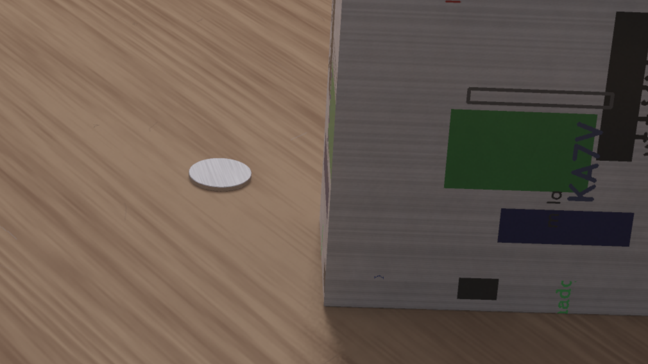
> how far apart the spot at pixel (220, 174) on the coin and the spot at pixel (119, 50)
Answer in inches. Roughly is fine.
5 inches
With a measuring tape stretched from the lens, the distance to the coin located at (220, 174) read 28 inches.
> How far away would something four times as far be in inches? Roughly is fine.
112 inches
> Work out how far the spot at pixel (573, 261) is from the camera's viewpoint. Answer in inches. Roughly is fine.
25 inches
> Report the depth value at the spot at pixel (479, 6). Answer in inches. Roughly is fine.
23 inches
